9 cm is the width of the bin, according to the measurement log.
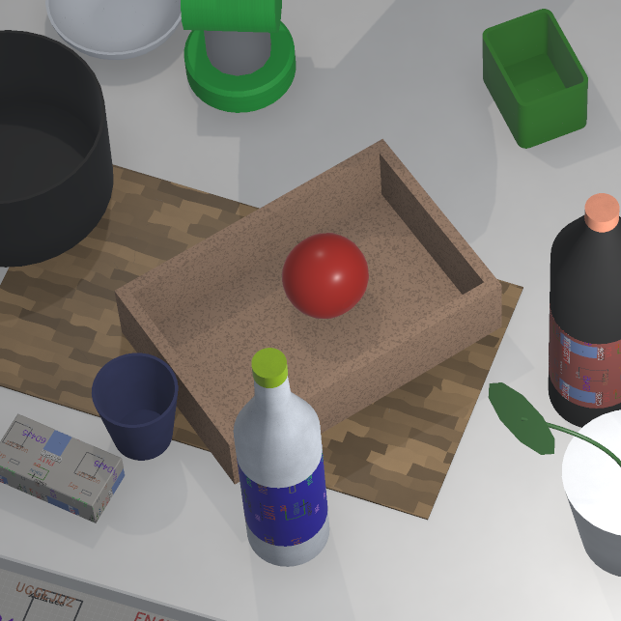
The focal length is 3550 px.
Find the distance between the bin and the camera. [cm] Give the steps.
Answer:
Actual size: about 9.0 cm, as given
Edges: (494, 100), (576, 56)
Size in the image = sqrt((576 - 494)^2 + (100 - 56)^2) = 93 px
Distance from the camera = focal length * actual size / size in the image = 3550 * 9.0 / 93 = 343.5 cm
